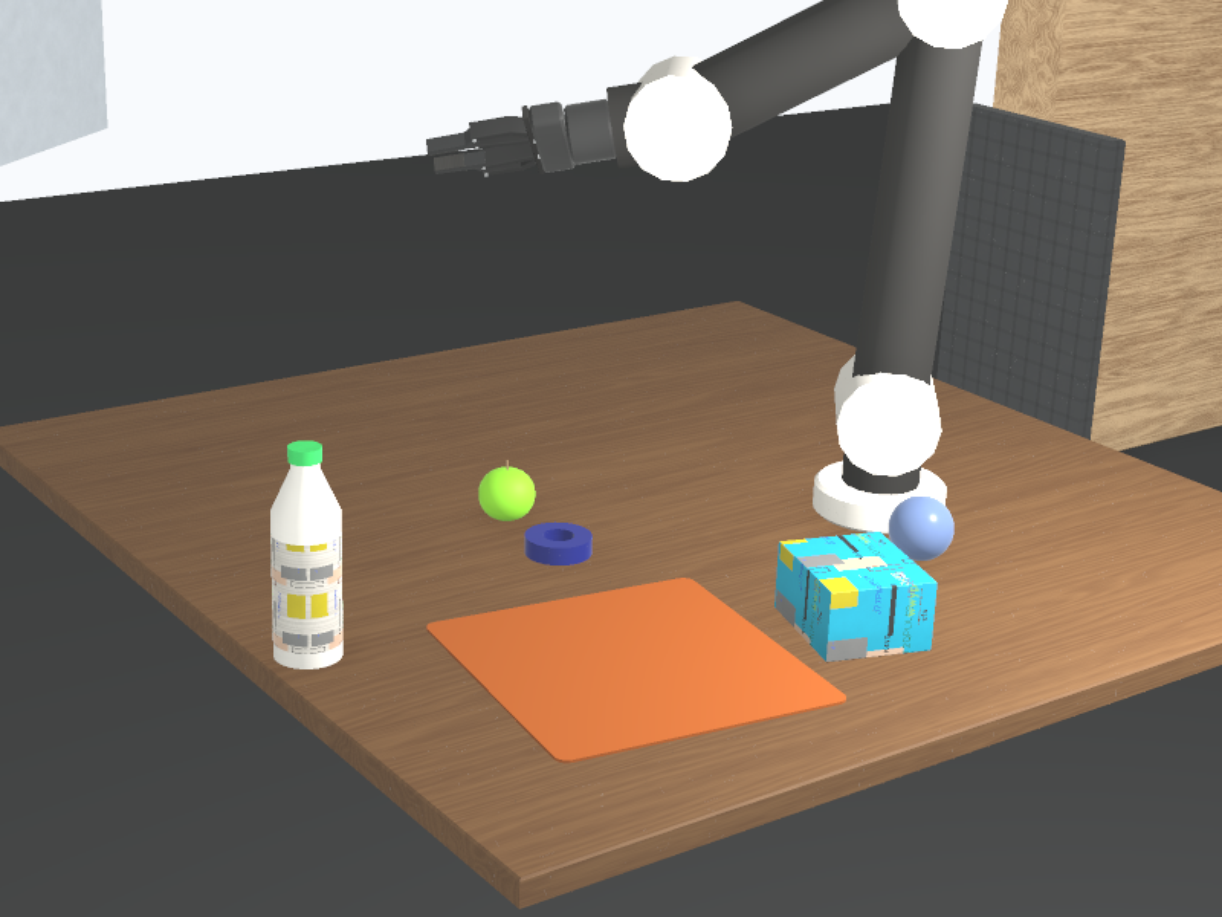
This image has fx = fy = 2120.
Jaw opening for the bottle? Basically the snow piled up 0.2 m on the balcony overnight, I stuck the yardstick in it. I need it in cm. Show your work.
Depth ~ 185.5 cm
Edge pixels: (271, 555), (341, 554)
Size in pixels = sqrt((341 - 271)**2 + (555 - 554)**2) = 70 px
True size = depth * size in pixels / focal length = 185.5 * 70 / 2120 = 6.1 cm
